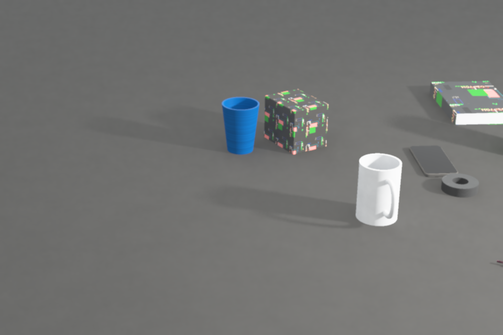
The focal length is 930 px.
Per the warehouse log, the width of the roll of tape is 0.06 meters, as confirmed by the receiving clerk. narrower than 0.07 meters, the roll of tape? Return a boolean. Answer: true
